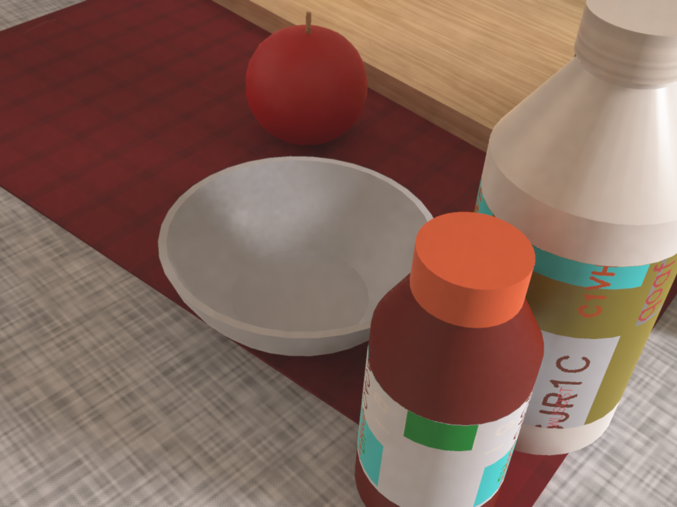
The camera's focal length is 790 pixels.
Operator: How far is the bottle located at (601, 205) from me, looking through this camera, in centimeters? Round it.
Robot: Approximately 20 centimeters
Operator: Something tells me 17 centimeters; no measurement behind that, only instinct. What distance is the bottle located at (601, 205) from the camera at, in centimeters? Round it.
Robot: Approximately 20 centimeters
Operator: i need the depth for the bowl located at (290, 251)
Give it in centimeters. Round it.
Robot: Approximately 34 centimeters
